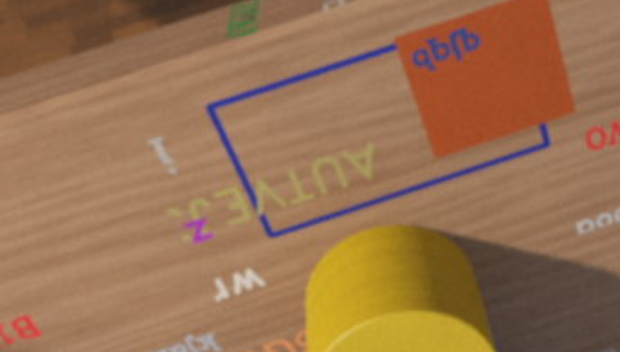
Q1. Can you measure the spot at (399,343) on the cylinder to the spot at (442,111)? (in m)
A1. 0.058 meters.

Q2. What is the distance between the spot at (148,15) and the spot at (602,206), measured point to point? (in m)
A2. 0.669 meters.

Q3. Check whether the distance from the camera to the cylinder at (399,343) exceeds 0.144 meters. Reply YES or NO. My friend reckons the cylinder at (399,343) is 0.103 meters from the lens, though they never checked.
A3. YES.

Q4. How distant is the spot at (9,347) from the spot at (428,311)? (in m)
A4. 0.115 meters.

